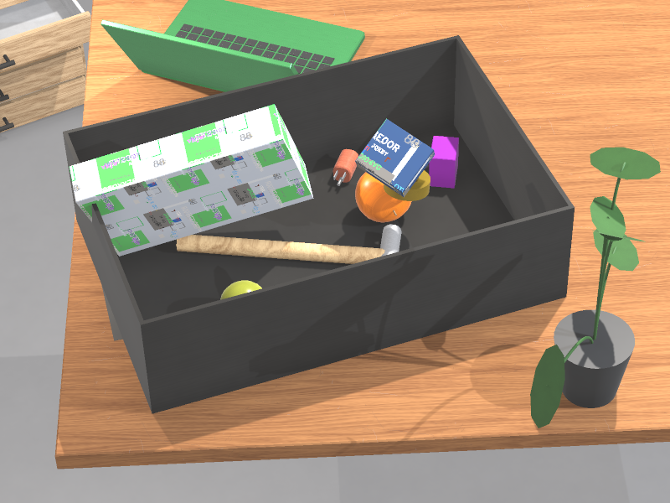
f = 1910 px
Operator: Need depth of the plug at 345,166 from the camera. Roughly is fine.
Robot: 2.8 m
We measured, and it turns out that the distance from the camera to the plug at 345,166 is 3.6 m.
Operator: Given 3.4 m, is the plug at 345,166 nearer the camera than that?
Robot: no
